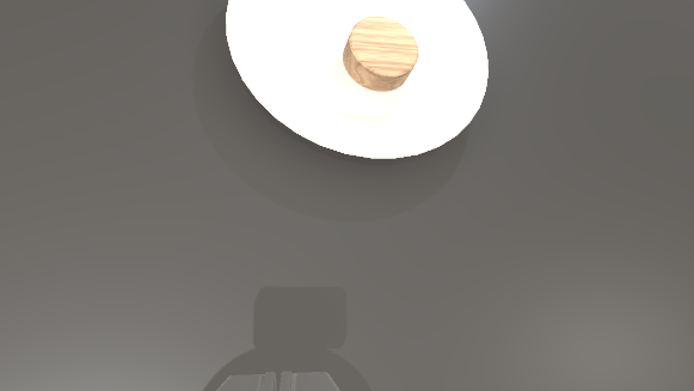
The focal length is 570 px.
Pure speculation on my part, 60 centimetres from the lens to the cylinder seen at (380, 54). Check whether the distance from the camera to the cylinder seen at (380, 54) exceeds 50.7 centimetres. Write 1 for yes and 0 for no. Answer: 0
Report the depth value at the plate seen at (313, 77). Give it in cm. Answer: 38.8 centimetres.
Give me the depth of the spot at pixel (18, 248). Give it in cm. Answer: 30.3 centimetres.
